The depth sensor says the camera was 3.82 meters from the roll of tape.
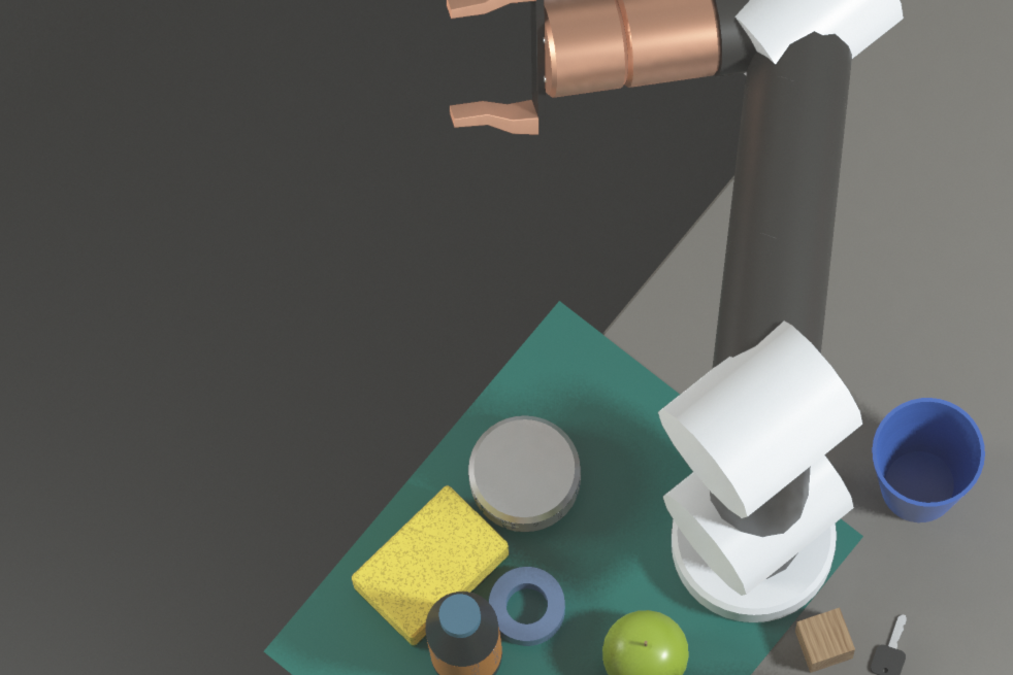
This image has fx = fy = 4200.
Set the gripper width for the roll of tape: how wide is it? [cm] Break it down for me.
Distance = 382.0 cm (your figure)
Edges: (497, 616), (562, 593)
Apparent span = sqrt((562 - 497)^2 + (616 - 593)^2) = 69 px
Real span = distance * apparent span / focal length = 382.0 * 69 / 4200 = 6.3 cm
